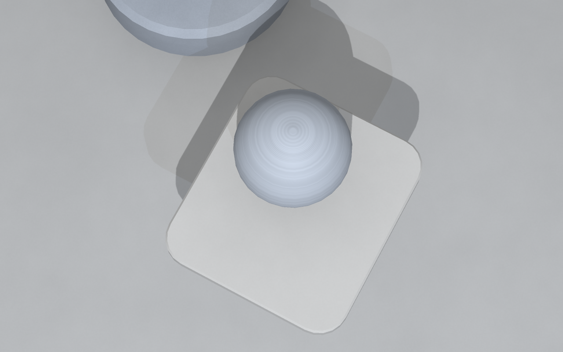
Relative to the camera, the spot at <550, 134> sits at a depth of 77.3 centimeters.
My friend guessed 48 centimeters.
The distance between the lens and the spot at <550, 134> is 77.3 centimeters.
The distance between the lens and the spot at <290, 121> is 64.4 centimeters.
